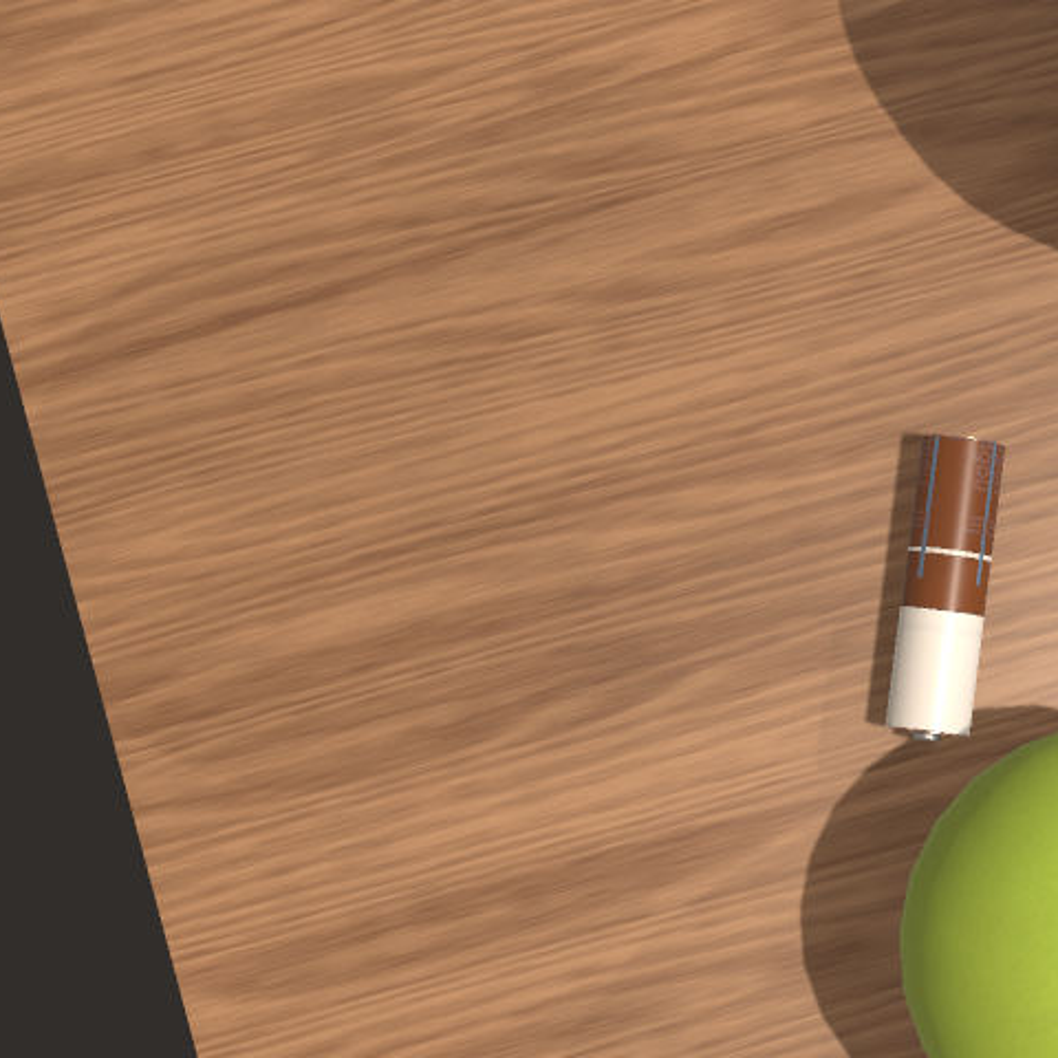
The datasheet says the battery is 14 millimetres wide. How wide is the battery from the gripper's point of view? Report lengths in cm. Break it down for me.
Physical span ≈ 1.4 cm (as stated)
So the width is 1.4 cm.
